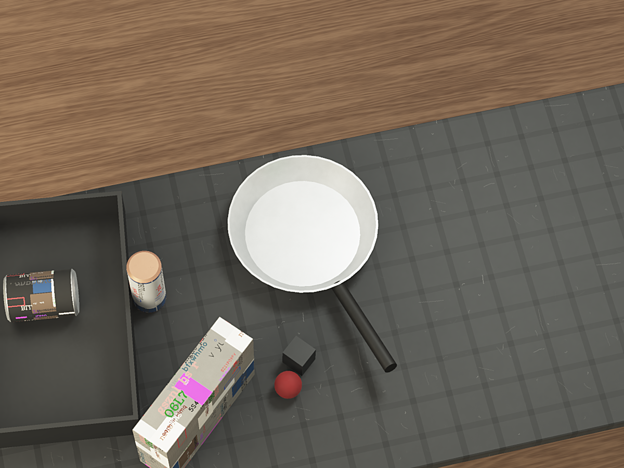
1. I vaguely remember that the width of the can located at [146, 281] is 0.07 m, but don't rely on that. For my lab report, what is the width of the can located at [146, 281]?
Around 0.05 m
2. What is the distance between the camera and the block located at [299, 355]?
Around 2.69 m
